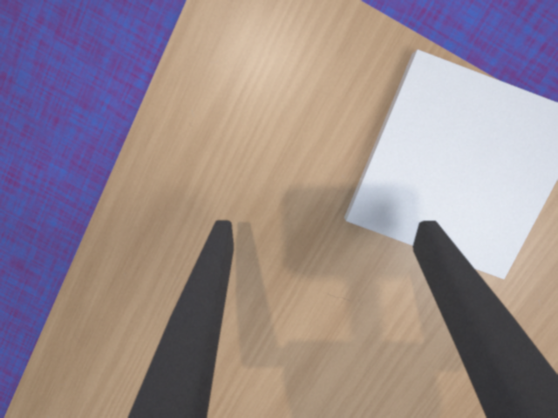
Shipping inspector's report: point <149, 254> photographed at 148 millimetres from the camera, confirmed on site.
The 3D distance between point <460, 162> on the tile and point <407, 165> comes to 18 millimetres.
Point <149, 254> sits 148 millimetres from the camera.
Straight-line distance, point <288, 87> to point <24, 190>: 114 millimetres.
